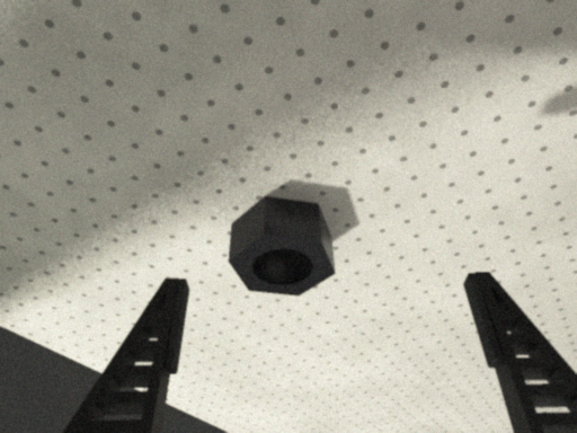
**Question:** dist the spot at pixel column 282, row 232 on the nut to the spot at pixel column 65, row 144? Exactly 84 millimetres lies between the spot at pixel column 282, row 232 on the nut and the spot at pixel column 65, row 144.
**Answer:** 84 millimetres.

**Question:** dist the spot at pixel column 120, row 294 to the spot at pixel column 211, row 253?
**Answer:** ~60 millimetres.

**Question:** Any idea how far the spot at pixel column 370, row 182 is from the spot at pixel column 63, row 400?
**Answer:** ~2433 millimetres.

